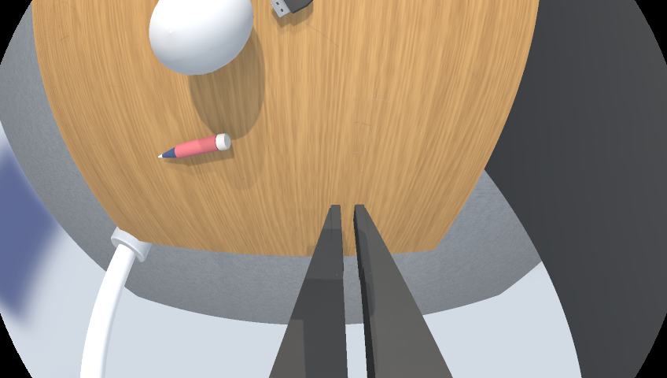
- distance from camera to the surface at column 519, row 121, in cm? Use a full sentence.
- The surface at column 519, row 121 has a depth from the camera of 39.7 cm.
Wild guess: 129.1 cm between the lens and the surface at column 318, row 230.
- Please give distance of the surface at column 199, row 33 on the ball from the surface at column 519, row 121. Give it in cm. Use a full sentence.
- A string stretched from the surface at column 199, row 33 on the ball to the surface at column 519, row 121 would measure 62.6 cm.
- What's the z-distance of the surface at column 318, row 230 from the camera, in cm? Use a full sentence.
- The range from the camera to the surface at column 318, row 230 is 28.3 cm.
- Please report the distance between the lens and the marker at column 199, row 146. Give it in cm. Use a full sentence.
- The marker at column 199, row 146 has a depth from the camera of 17.2 cm.
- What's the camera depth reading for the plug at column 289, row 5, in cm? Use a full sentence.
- The distance from the camera to the plug at column 289, row 5 is 10.9 cm.
